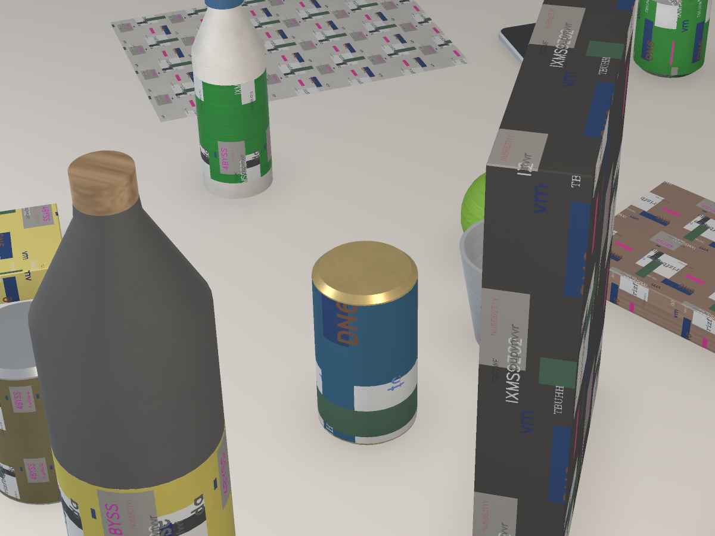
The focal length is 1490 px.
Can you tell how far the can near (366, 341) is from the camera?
around 91.8 cm
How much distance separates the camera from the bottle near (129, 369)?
around 68.1 cm
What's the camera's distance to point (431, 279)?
around 112 cm
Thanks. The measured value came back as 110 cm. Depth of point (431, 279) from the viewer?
110 cm
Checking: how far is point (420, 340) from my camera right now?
around 104.2 cm
